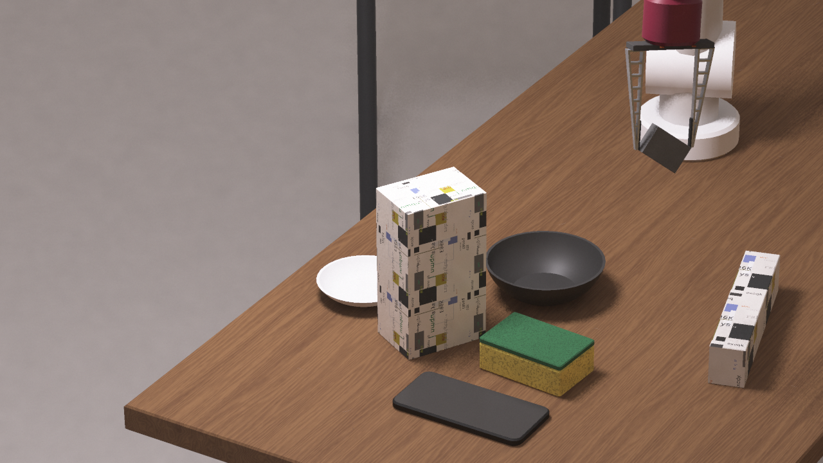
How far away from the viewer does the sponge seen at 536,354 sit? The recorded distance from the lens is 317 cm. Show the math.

Distance = 317.0 cm (given)
Answer: 317.0 cm
